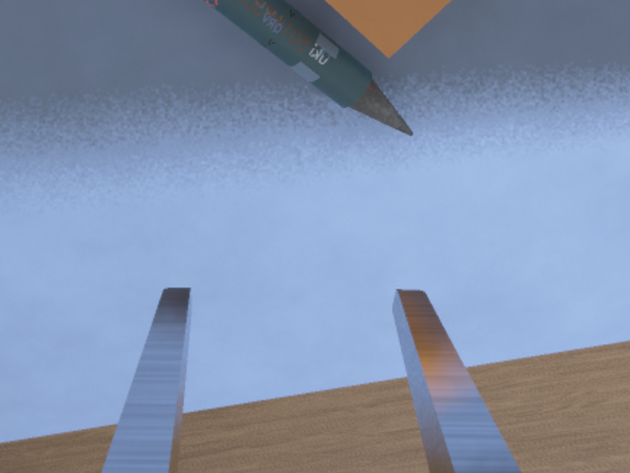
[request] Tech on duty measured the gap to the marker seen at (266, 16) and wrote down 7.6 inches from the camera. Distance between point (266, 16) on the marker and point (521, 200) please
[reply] 6.1 inches
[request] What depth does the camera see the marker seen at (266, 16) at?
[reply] 7.6 inches
